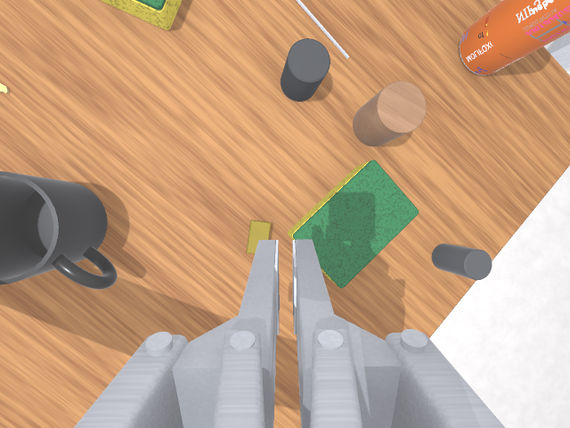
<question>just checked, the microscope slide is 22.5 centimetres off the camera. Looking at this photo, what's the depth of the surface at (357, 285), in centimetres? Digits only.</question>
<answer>32.8</answer>
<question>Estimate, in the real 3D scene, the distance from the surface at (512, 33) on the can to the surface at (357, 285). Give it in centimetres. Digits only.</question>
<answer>25.7</answer>
